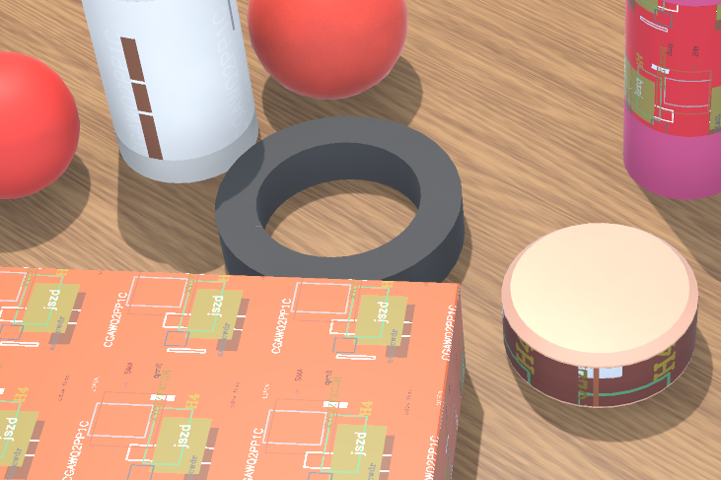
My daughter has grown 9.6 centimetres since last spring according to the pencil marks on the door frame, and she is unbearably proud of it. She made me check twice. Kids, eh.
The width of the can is 8.3 centimetres.
